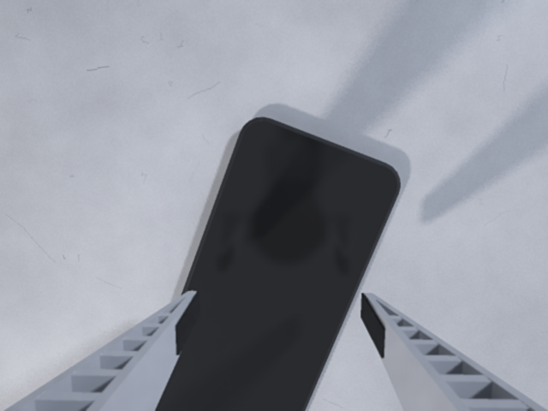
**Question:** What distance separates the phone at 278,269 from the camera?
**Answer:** 16.1 centimeters

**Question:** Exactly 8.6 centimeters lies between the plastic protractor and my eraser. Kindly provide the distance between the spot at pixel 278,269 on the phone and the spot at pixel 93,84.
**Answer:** 12 centimeters

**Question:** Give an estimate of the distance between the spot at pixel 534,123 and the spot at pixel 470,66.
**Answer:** 3.9 centimeters

